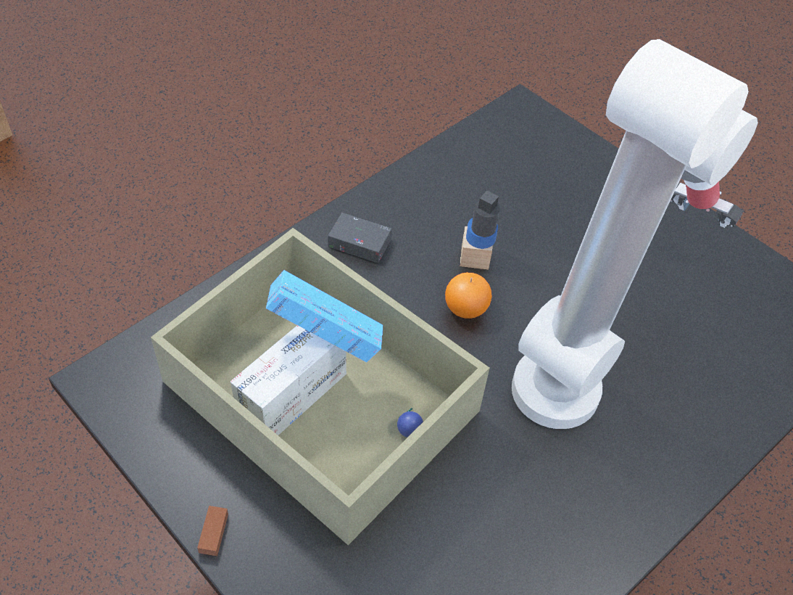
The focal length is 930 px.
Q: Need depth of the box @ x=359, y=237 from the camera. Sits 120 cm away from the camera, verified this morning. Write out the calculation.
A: Depth ≈ 120.0 cm (your figure)
Answer: 120.0 cm
